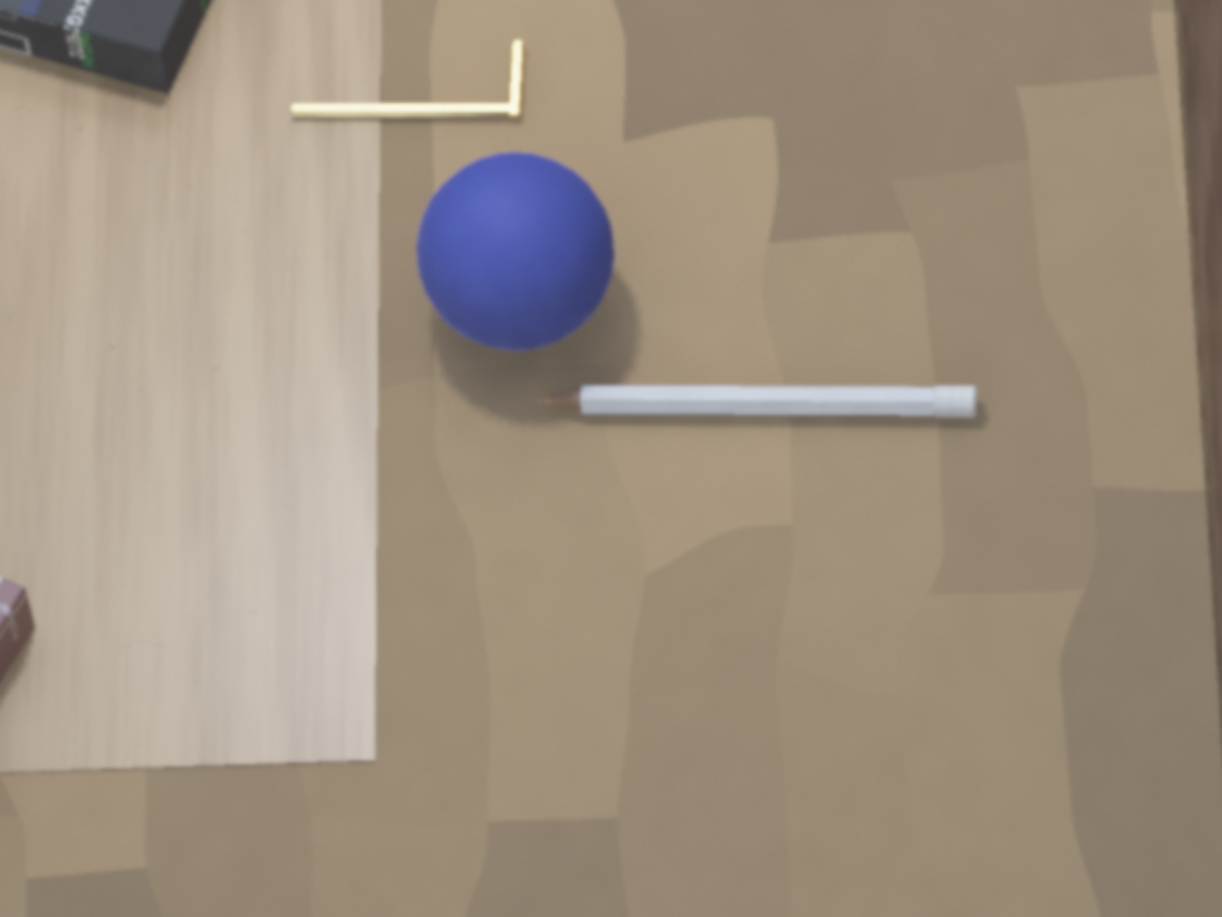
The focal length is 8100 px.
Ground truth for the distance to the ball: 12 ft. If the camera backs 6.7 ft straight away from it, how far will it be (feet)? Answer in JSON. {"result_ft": 18.7}
